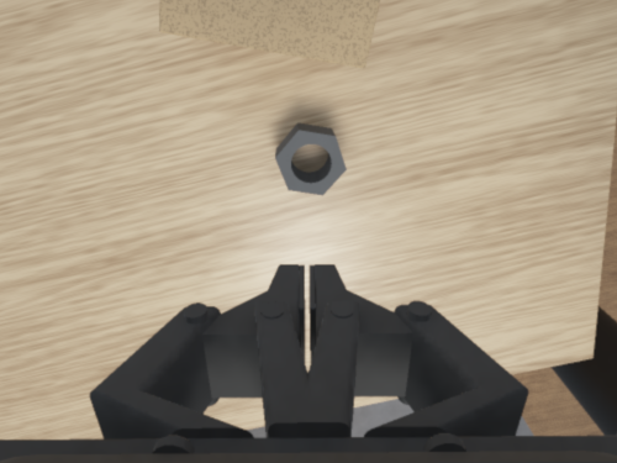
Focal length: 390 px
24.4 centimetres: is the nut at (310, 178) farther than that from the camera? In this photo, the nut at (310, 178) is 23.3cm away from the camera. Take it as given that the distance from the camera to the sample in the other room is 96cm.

no

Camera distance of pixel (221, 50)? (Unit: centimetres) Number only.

20.7

